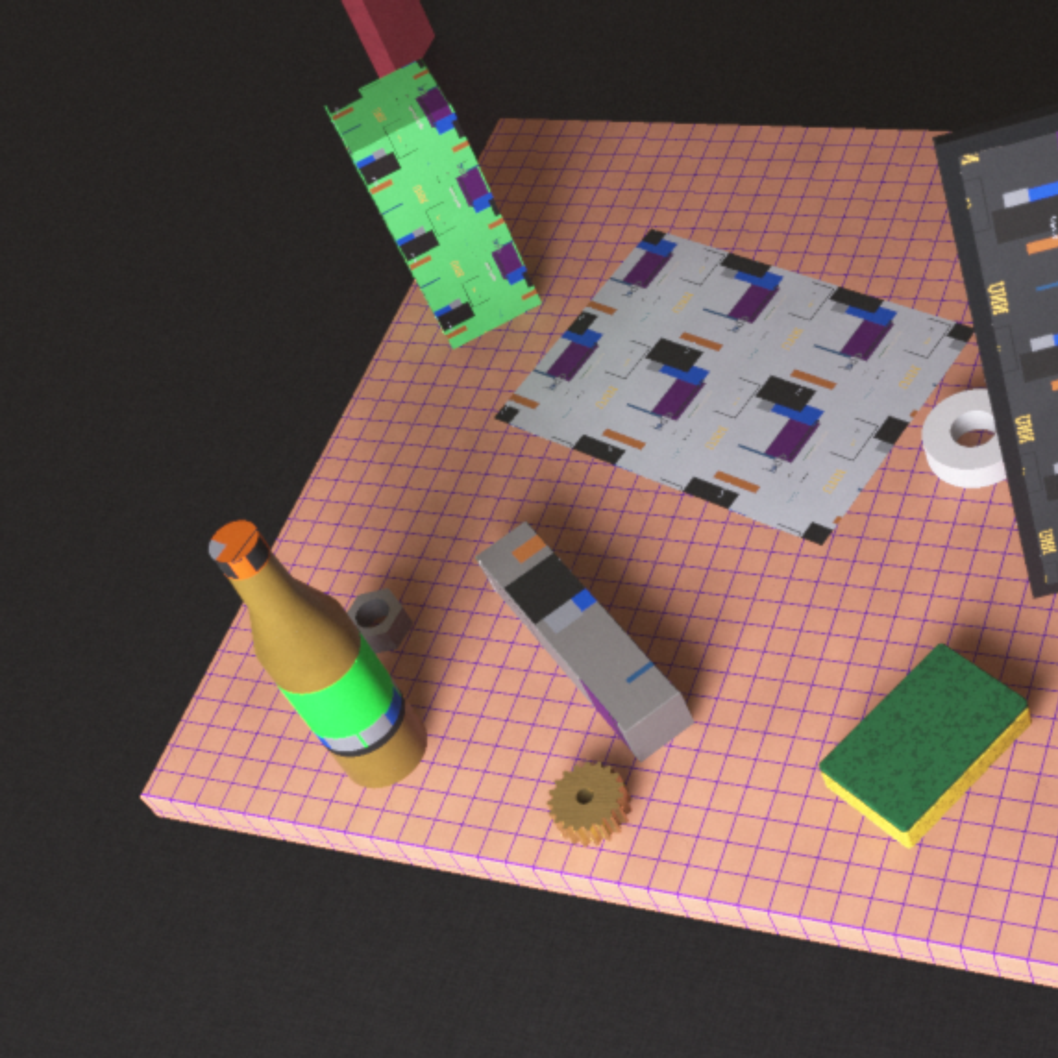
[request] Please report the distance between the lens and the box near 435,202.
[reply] 56.4 inches
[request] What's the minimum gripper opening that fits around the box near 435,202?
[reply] 3 inches
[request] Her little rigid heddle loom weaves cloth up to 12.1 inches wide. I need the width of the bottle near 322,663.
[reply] 2.3 inches
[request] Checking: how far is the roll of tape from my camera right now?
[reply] 52.1 inches
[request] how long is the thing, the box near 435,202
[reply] 8.3 inches
